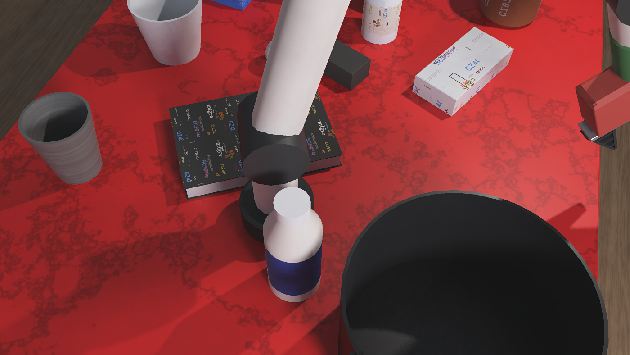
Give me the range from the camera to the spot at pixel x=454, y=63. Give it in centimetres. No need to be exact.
I'd say 73 centimeters.

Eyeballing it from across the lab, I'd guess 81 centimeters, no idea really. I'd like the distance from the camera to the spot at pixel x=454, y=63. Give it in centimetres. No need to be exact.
Roughly 73 centimeters from the viewpoint.

